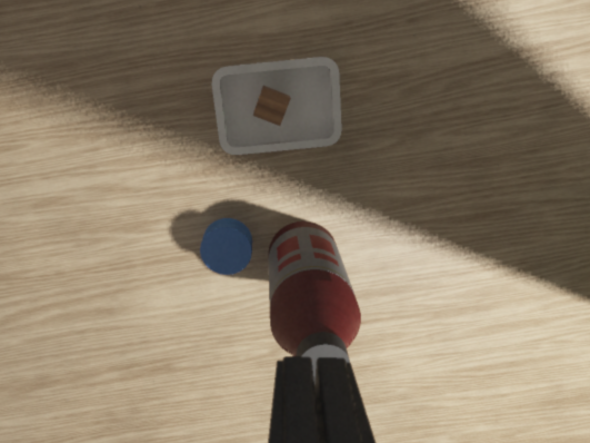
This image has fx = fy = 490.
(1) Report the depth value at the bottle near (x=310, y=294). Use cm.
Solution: about 30.4 cm
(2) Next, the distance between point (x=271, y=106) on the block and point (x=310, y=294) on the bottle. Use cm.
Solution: about 14.3 cm
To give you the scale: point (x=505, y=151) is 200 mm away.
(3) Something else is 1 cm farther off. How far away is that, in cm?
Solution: 21 cm
